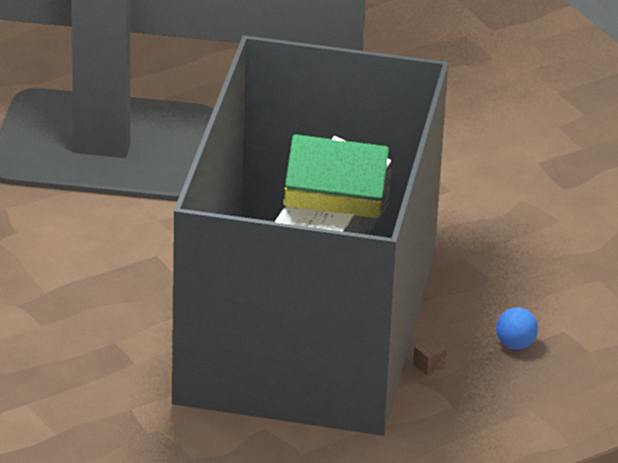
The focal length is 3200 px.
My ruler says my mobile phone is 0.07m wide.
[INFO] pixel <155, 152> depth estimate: 3.29m
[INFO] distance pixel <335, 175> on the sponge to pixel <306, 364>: 0.18m
